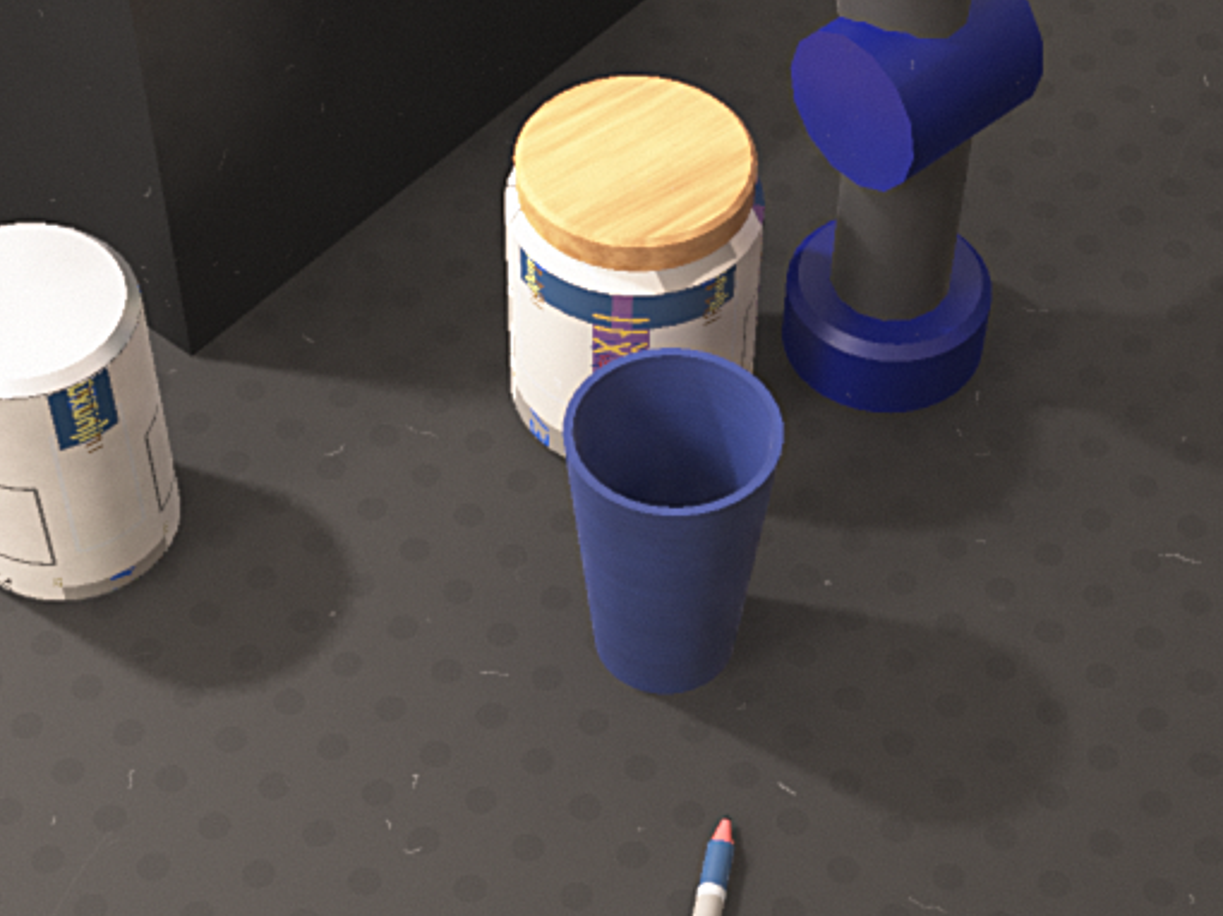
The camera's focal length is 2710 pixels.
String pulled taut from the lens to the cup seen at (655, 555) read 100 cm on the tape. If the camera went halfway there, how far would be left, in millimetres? 500
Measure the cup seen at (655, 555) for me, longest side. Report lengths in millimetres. 139
